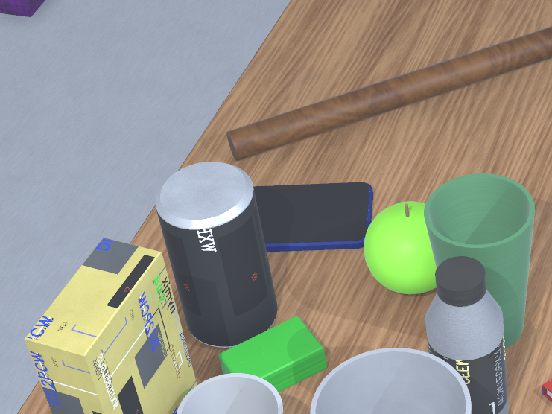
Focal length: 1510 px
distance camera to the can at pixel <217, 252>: 0.992 m
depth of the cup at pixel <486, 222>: 1.01 m
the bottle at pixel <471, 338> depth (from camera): 0.907 m
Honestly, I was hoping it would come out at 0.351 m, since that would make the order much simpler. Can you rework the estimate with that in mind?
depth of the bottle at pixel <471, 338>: 0.907 m
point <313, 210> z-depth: 1.139 m
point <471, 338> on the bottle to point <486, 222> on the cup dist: 0.126 m
